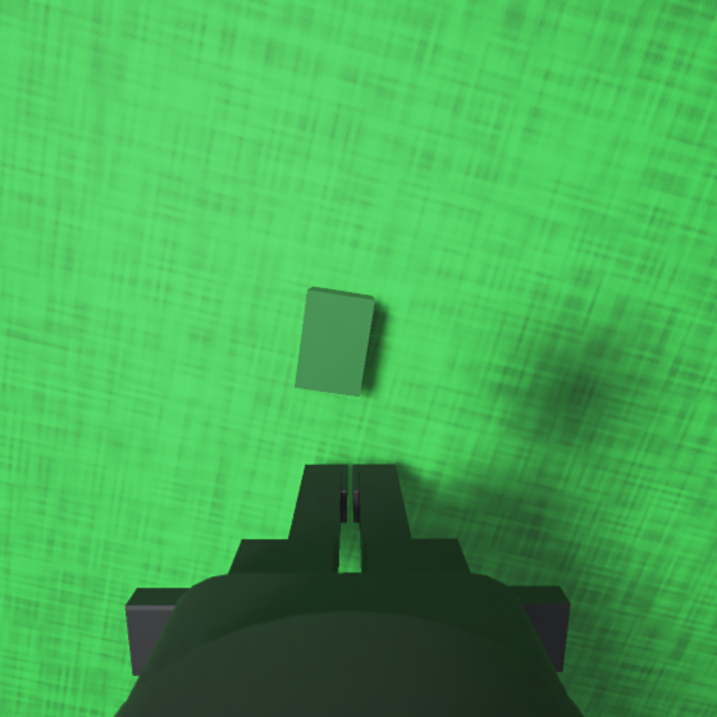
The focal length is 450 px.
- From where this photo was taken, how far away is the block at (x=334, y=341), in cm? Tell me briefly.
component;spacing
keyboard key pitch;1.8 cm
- 13.8 cm from the camera.
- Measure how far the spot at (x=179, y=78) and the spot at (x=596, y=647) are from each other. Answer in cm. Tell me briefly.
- About 25.7 cm apart.
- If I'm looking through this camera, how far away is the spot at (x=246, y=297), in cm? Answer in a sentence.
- It's roughly 15.3 cm from the lens.
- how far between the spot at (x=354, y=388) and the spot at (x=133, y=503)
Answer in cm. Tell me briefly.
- About 9.9 cm.
